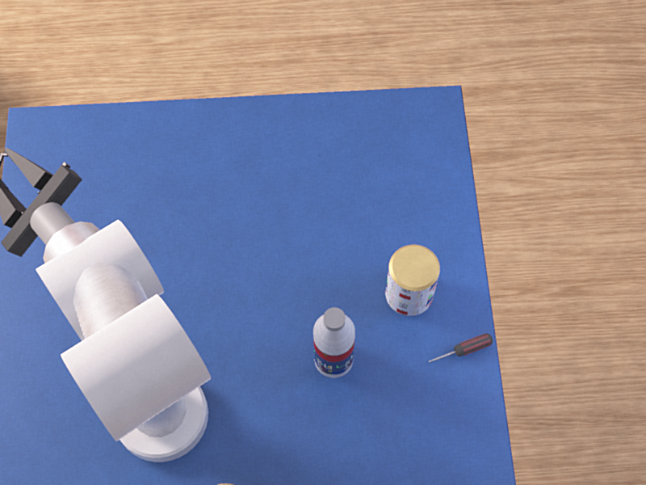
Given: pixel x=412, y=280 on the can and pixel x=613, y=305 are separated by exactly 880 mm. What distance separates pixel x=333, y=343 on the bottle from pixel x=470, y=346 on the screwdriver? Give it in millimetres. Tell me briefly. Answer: It comes to 174 mm.
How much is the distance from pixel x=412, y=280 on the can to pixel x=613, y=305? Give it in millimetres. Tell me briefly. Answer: 880 mm
